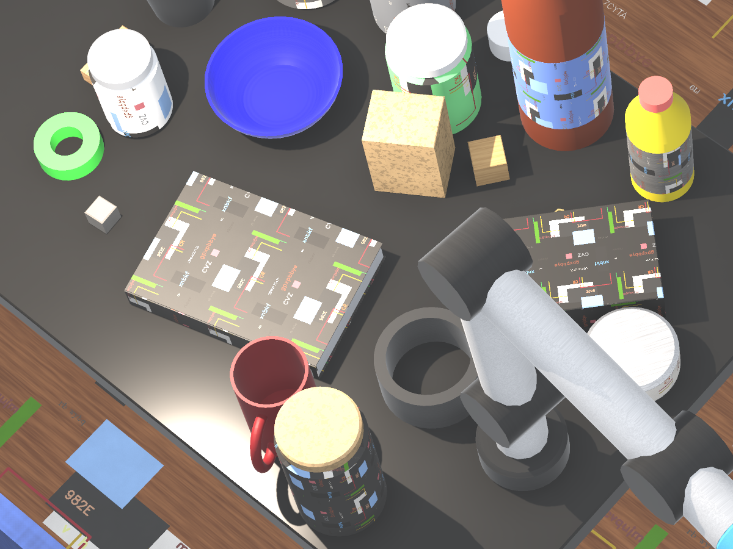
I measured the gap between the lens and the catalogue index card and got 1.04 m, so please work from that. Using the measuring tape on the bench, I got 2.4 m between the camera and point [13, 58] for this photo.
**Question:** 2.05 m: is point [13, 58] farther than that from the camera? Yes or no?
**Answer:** Yes

